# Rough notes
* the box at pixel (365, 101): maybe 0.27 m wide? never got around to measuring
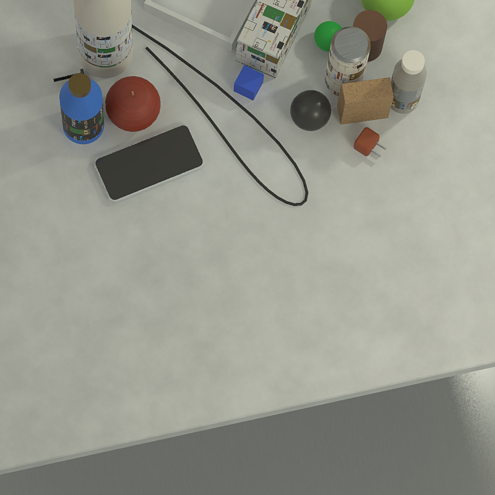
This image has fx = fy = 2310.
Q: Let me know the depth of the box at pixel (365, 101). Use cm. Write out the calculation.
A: Actual span ≈ 7.8 cm
Edge pixels: (337, 104), (393, 97)
Apparent span = √((393 - 337)² + (104 - 97)²) = 56 px
Depth = focal length · actual span / apparent span = 2310 · 7.8 / 56 = 321.8 cm
